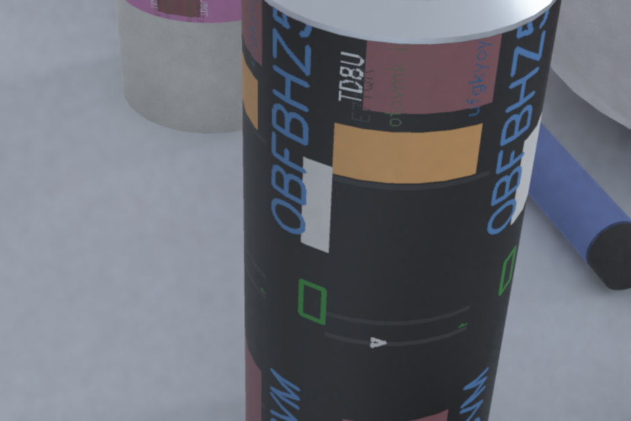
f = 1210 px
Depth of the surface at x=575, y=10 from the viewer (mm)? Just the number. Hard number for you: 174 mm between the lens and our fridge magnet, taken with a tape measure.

416

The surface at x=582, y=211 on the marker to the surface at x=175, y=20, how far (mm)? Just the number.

131

